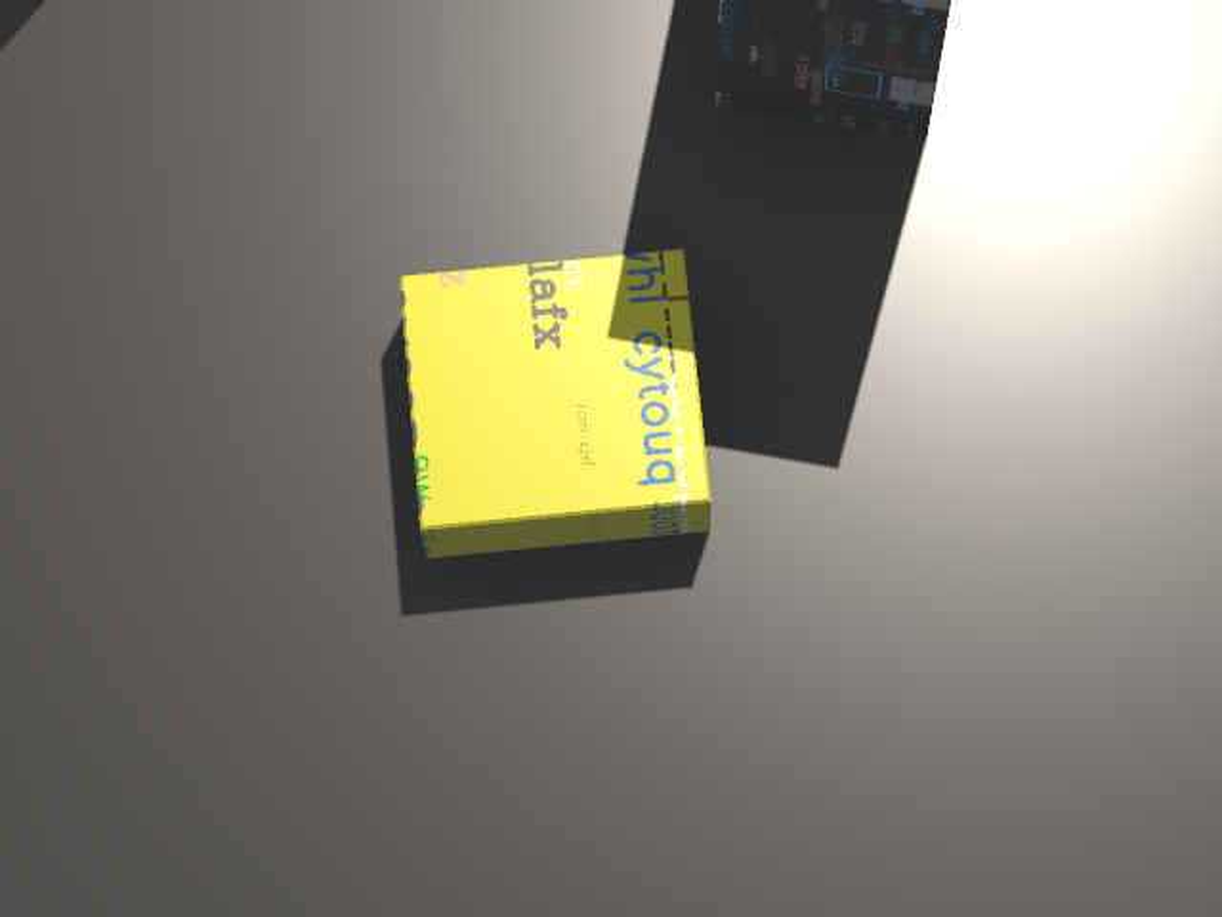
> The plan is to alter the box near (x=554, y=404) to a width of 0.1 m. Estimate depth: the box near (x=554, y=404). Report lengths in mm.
946 millimetres
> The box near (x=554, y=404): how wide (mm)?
75 millimetres
